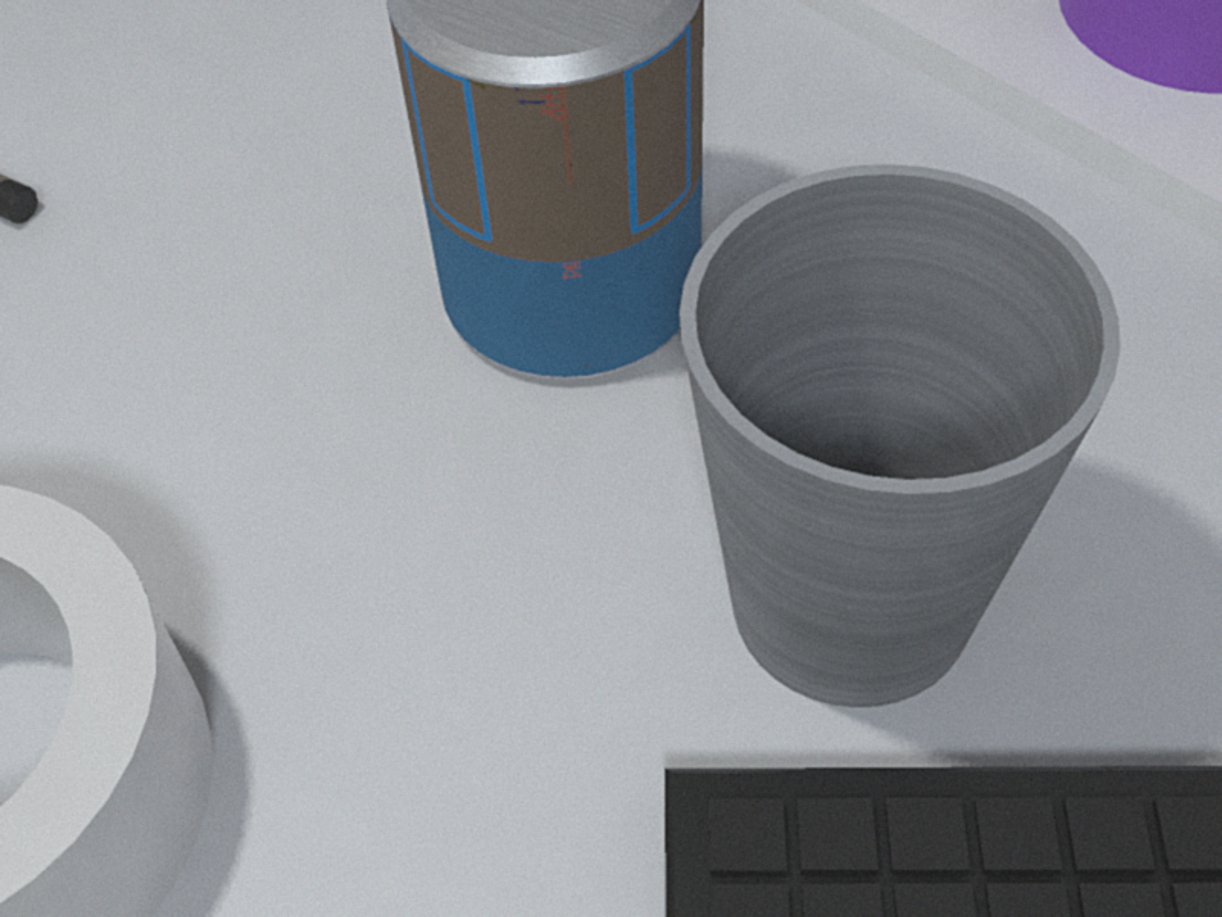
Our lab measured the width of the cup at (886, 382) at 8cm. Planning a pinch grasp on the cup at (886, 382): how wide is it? 8cm
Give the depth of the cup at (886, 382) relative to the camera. 36.4cm
